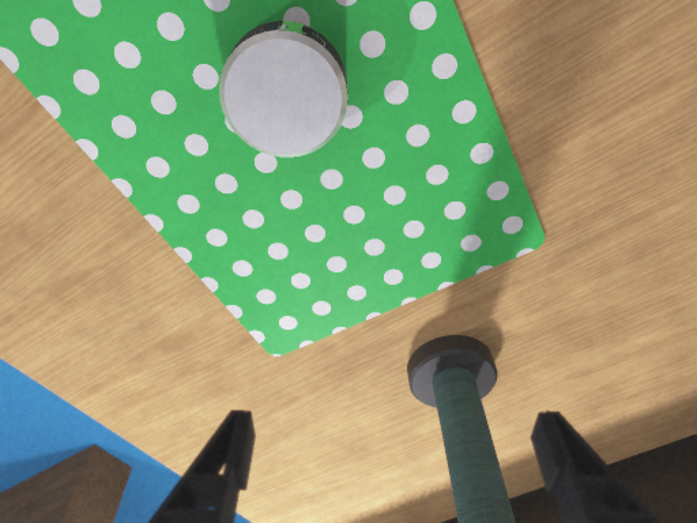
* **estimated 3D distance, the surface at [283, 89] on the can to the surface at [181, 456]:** 48 cm.
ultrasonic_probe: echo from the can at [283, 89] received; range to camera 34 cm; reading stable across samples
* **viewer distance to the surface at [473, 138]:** 40 cm.
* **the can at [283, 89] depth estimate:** 34 cm.
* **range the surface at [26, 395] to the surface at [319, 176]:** 149 cm.
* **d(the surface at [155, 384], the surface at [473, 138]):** 40 cm.
